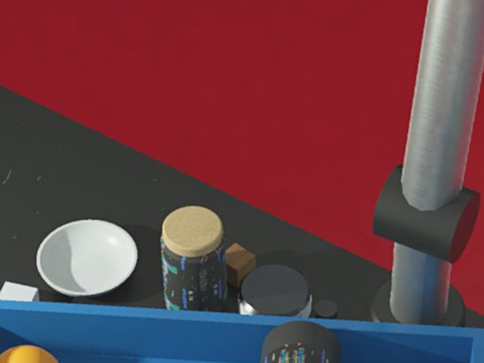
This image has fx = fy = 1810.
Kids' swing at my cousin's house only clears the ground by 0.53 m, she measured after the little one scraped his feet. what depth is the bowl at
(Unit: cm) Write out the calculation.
Actual span ~ 11.6 cm
Opposite edges: (37, 258), (135, 258)
Span in pixels = 135 - 37 = 98 px
Distance = focal length * actual span / span in pixels = 1810 * 11.6 / 98 = 214.2 cm
